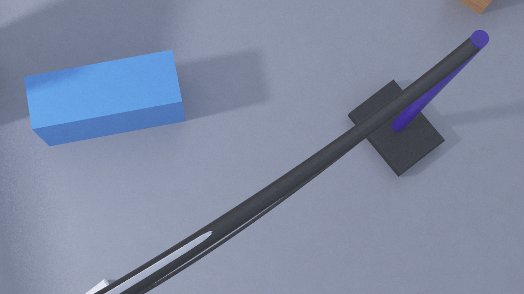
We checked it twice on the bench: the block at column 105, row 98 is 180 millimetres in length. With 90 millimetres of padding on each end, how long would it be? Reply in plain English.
That comes to 360 millimetres.
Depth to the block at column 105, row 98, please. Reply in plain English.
744 millimetres.
